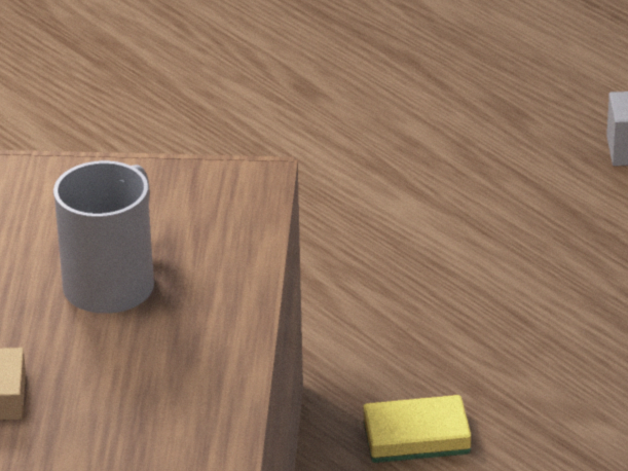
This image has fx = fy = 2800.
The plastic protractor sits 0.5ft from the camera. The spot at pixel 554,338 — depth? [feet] 9.2ft
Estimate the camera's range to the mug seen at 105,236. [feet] 7.7ft
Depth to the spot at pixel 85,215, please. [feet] 7.7ft
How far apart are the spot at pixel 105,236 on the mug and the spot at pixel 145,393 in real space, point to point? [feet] 0.5ft
